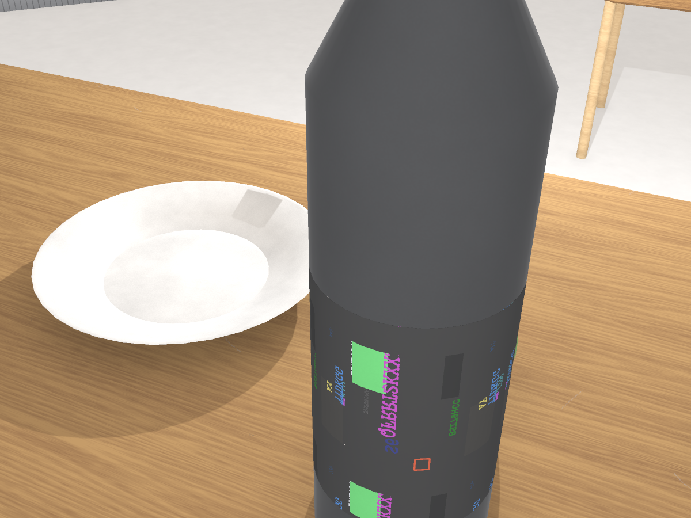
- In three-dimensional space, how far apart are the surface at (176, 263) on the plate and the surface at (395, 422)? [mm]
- Around 314 mm
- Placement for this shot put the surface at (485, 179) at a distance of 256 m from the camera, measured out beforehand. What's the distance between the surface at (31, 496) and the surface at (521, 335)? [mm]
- Around 310 mm
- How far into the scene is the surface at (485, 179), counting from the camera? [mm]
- About 256 mm, going by the photo. Is 256 m a typo?
